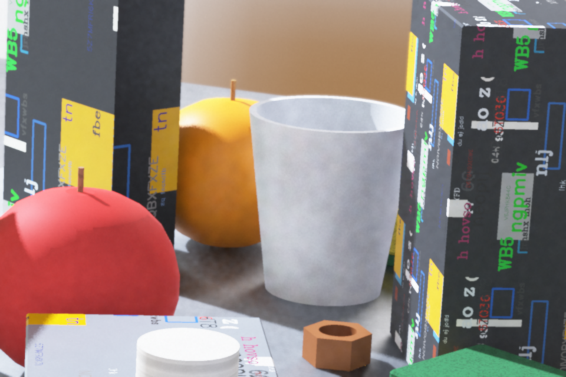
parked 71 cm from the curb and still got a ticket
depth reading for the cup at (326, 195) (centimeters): 101
